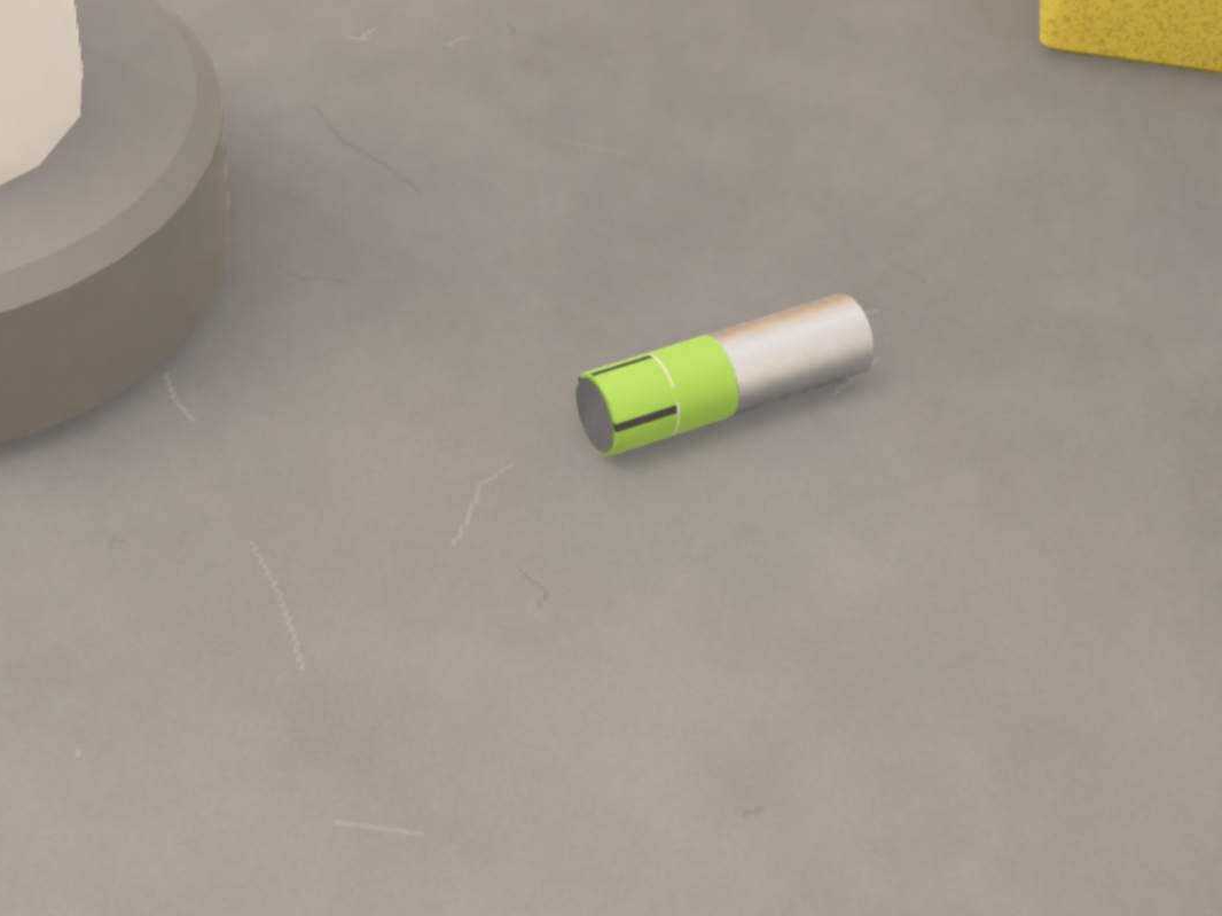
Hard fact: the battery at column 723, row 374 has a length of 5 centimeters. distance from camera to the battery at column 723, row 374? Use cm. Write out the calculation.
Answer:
Real span = 5.0 cm (given)
Endpoints: (580, 420), (869, 325)
Span in pixels = √((869 - 580)² + (420 - 325)²) = 304 px
Focal length ≈ 2070 px
Distance = focal length × real span / span in pixels = 2070 × 5.0 / 304 = 34.0 cm
